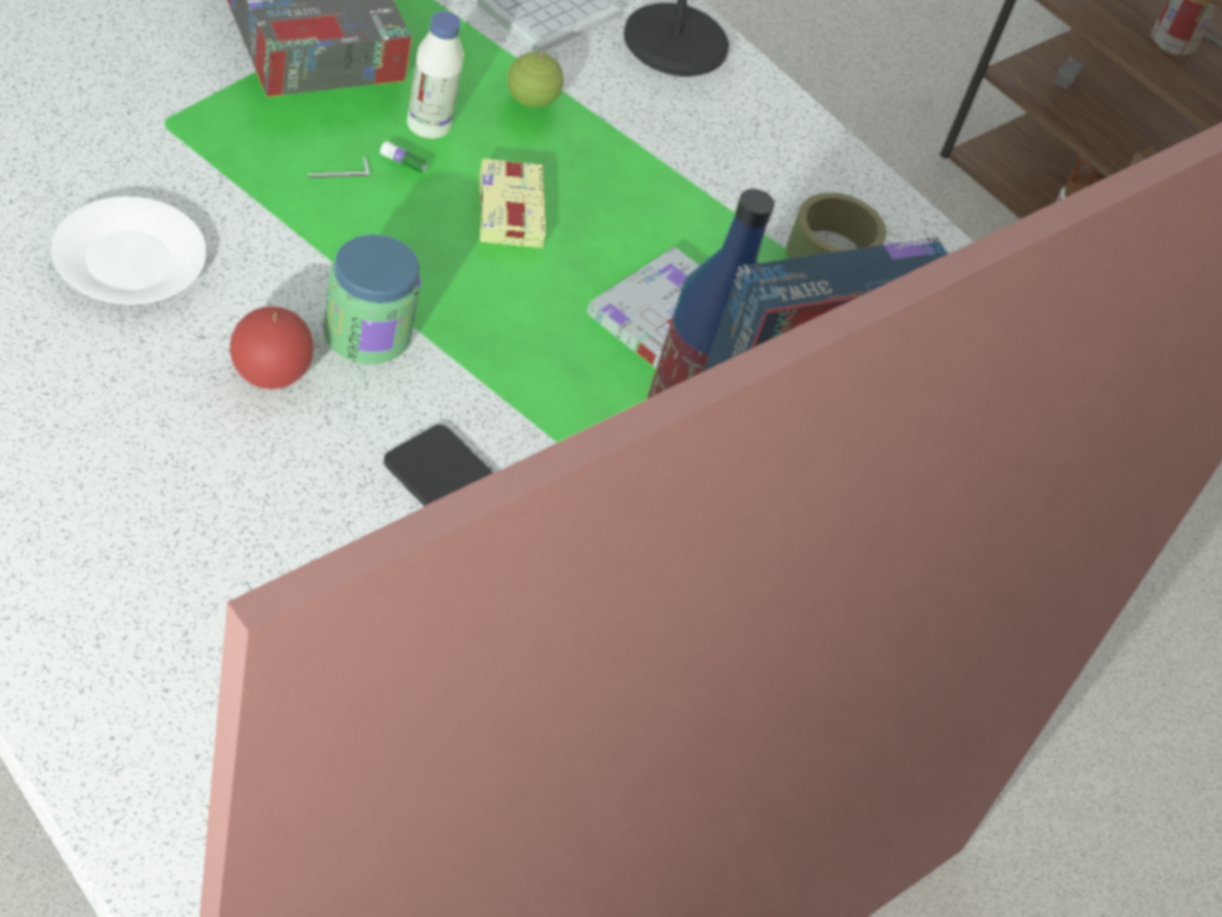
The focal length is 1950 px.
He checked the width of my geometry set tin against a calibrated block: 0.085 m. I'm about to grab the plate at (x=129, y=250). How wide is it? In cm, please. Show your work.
Distance from the camera: about 185.8 cm
Edges: (52, 250), (204, 250)
Span in the image = 204 - 52 = 152 px
Actual span = distance from the camera * span in the image / focal length = 185.8 * 152 / 1950 = 14.5 cm
